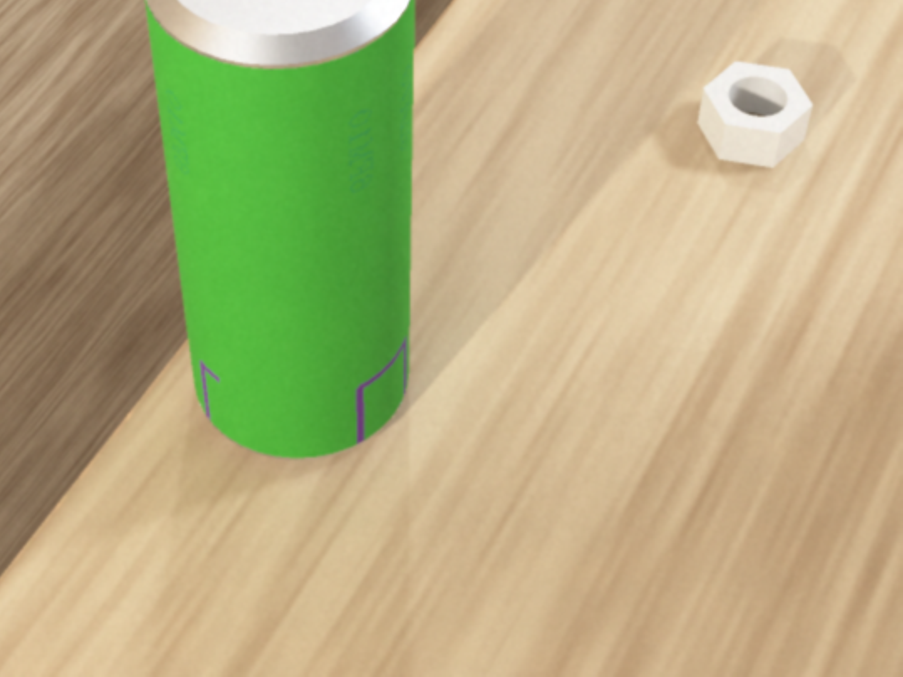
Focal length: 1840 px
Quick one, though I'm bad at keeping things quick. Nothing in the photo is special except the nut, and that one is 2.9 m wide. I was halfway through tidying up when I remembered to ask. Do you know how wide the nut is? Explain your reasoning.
2.9 m can't be right, so I'll go by the picture.
Distance ≈ 50.5 cm
Endpoints: (700, 105), (806, 122)
Span in the image = √((806 - 700)² + (122 - 105)²) = 107 px
Actual span = distance · span in the image / focal length = 50.5 · 107 / 1840 = 2.9 cm
